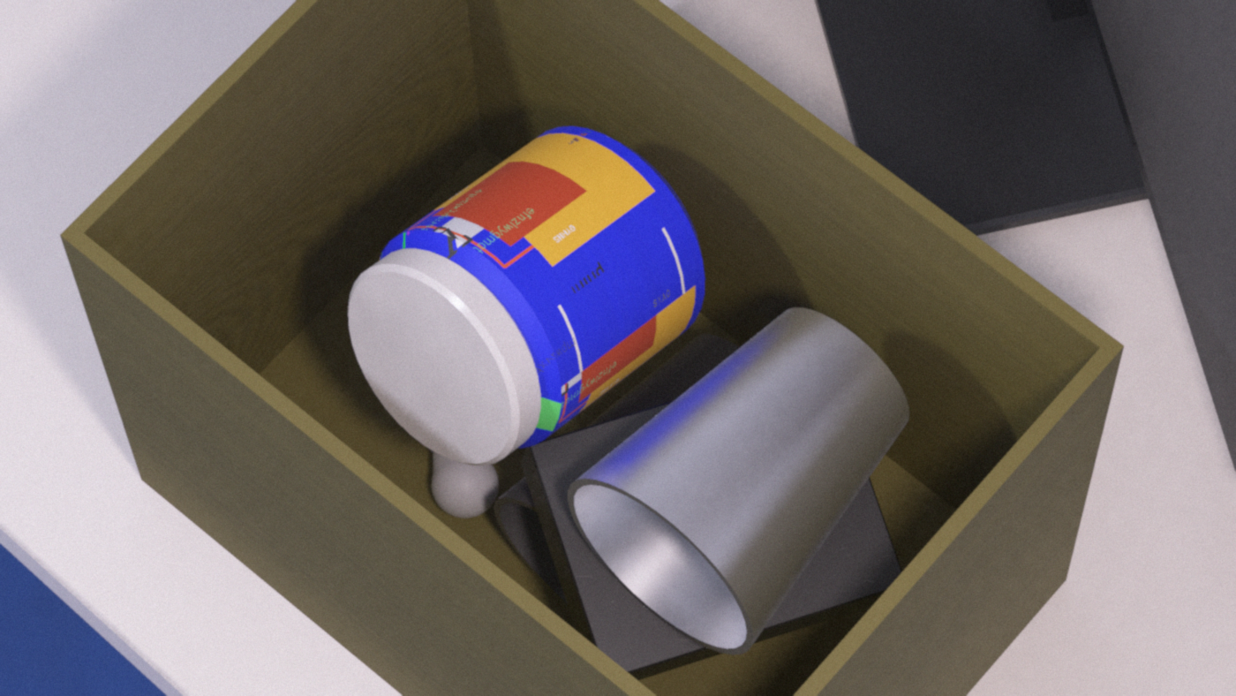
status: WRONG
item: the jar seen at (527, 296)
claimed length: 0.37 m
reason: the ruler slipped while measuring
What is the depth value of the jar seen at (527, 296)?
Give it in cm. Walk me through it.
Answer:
Actual size ≈ 12.8 cm
Endpoints: (381, 401), (674, 192)
Size in the image = √((674 − 381)² + (401 − 192)²) = 360 px
Focal length ≈ 3960 px
Distance from the camera = focal length × actual size / size in the image = 3960 × 12.8 / 360 = 140.8 cm
